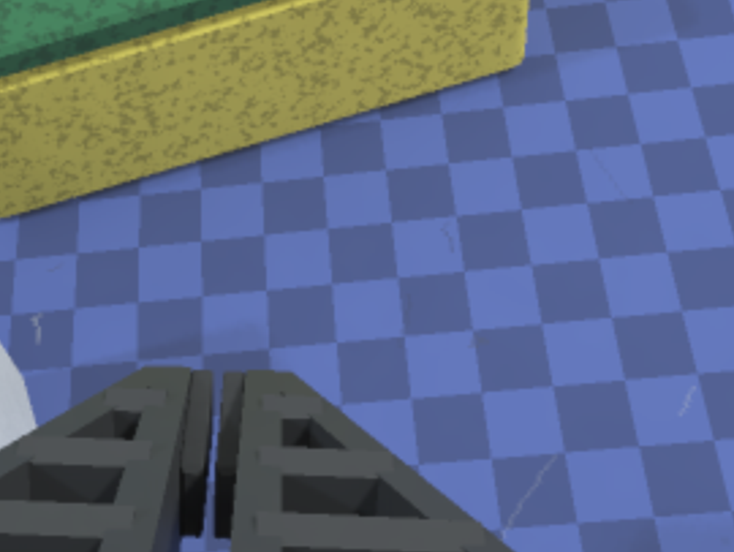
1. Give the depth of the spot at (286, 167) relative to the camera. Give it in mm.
207 millimeters.
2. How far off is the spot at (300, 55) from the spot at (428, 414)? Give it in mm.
58 millimeters.
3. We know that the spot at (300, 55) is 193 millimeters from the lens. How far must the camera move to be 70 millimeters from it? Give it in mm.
123 millimeters.
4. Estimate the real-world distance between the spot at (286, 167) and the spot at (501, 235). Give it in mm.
37 millimeters.
